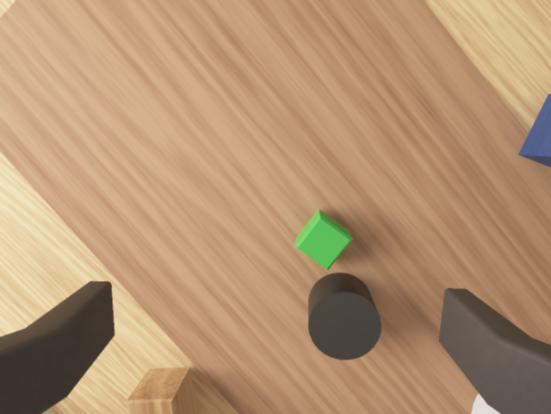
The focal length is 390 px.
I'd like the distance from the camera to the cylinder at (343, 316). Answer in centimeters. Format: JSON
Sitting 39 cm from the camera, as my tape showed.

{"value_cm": 39}

